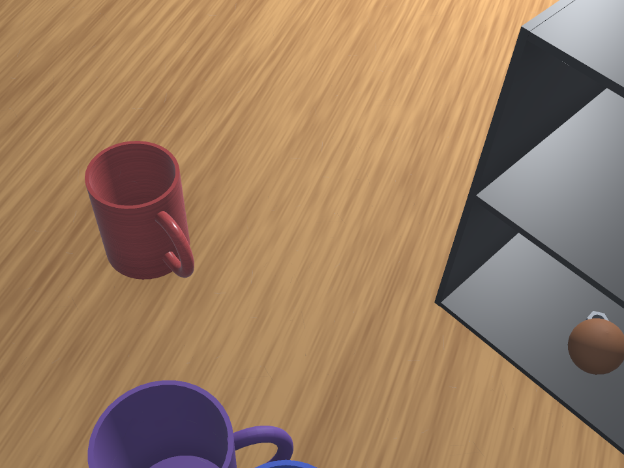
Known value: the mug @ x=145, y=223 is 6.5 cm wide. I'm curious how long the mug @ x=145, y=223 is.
11 cm
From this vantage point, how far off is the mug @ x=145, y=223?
55.5 cm
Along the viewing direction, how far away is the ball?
55.1 cm
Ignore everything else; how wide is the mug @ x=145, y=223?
6.5 cm
